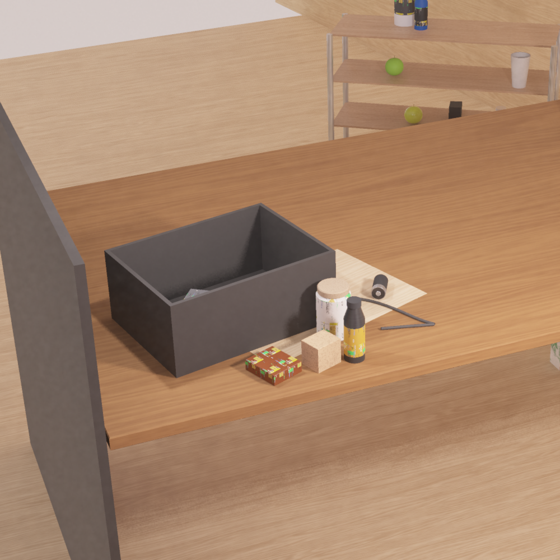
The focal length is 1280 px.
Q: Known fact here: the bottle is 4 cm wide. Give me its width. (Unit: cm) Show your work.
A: Real span ≈ 4.0 cm (given)
There's nothing to calculate: the width is 4.0 cm.
